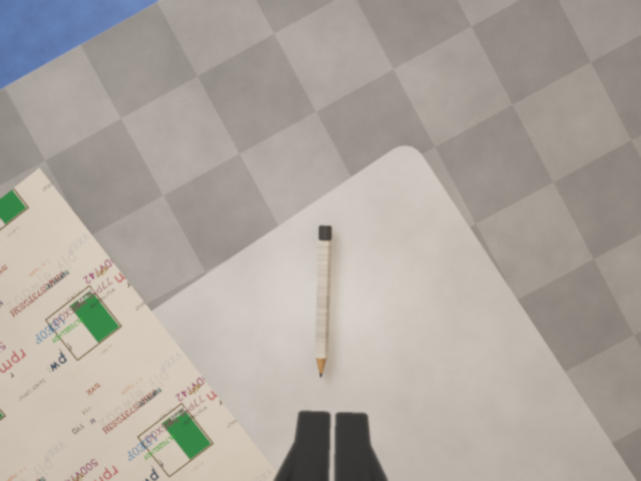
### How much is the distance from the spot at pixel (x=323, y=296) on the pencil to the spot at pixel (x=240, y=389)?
8.4 centimeters.

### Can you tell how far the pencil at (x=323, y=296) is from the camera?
26.4 centimeters.

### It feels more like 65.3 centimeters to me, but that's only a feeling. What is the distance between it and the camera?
26.4 centimeters.

